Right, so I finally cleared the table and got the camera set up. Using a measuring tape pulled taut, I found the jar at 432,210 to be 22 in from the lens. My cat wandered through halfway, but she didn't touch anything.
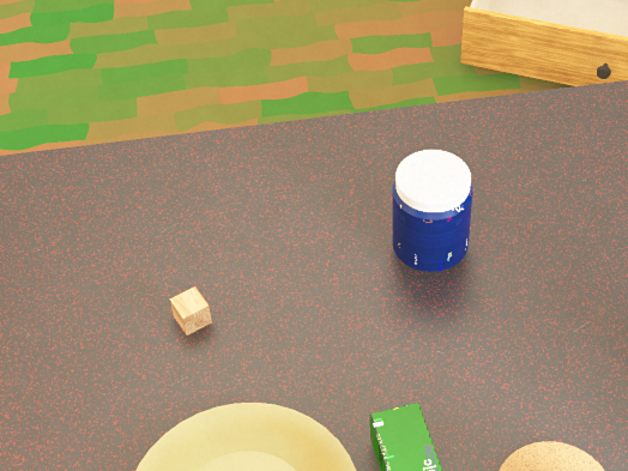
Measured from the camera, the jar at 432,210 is 22 in away.
